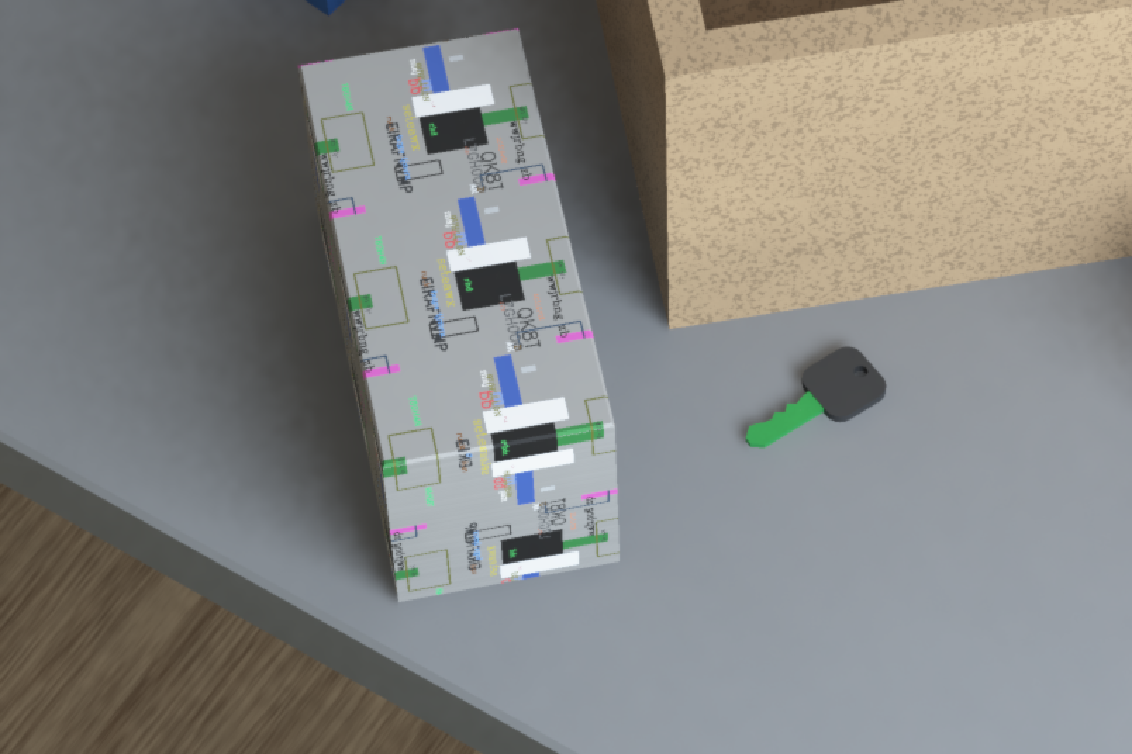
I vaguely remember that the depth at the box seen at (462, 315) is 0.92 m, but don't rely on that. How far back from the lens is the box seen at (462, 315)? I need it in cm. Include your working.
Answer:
Real size ≈ 15.2 cm
Opposite edges: (409, 47), (520, 578)
Size in the image = √((520 - 409)² + (578 - 47)²) = 542 px
Focal length ≈ 4480 px
Distance = focal length · real size / size in the image = 4480 · 15.2 / 542 = 125.6 cm
